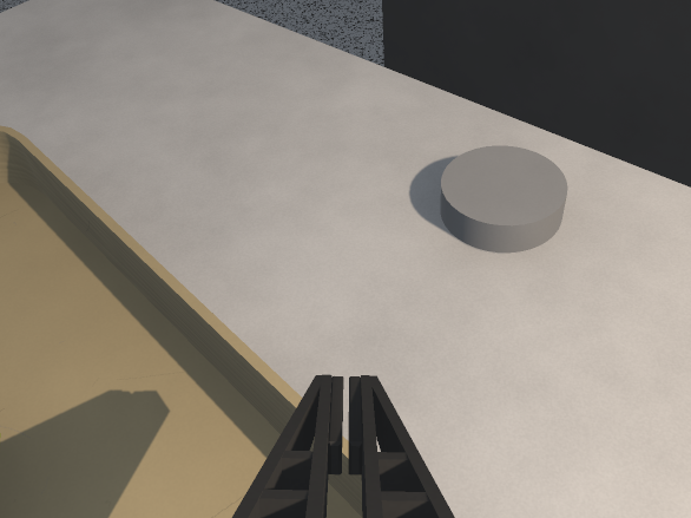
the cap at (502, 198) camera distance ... 23.5 centimetres
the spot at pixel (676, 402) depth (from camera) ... 19.2 centimetres
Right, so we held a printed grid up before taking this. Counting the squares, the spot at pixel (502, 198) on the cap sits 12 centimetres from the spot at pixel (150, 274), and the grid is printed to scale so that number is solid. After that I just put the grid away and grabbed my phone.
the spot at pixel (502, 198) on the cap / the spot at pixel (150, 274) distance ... 12 centimetres
